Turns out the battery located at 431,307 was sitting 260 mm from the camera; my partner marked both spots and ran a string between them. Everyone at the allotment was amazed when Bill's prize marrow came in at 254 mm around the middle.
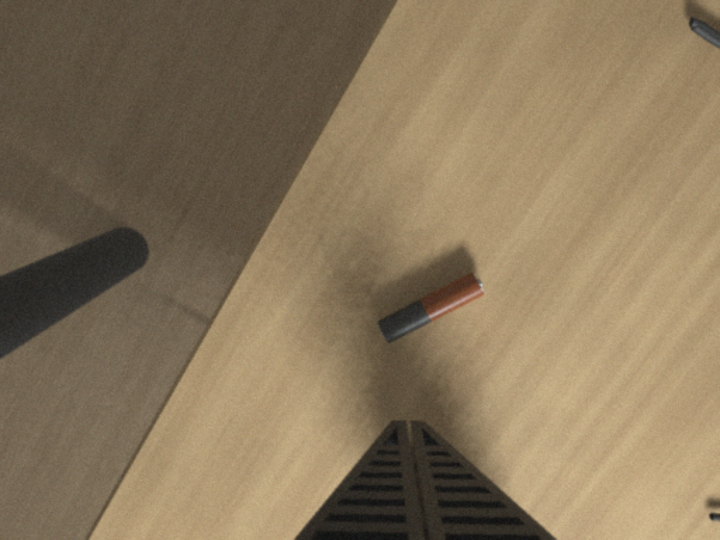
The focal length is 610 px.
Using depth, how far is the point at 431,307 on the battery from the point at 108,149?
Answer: Straight line: 1103 mm.
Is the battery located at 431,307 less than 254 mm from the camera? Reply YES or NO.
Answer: NO.
